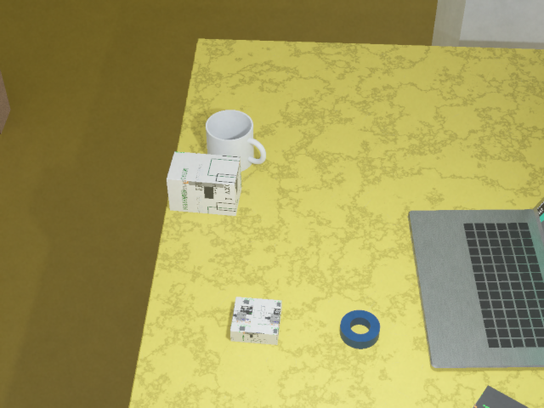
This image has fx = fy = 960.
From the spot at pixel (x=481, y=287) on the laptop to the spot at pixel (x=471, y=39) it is 87 cm.
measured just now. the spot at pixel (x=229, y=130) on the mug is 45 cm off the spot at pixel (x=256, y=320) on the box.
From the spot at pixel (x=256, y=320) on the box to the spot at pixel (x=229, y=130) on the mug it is 45 cm.
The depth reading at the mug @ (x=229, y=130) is 181 cm.
